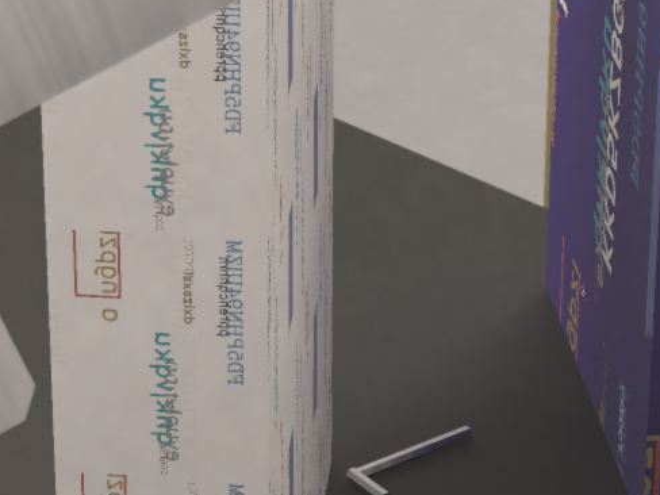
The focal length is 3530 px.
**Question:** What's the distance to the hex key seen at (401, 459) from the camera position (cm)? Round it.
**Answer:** 112

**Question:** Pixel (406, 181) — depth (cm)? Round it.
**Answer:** 129

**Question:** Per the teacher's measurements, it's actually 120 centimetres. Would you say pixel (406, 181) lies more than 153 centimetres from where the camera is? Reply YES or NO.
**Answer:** NO

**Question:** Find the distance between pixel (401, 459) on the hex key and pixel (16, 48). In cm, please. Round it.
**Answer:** 65

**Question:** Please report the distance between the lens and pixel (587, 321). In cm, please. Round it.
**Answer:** 107

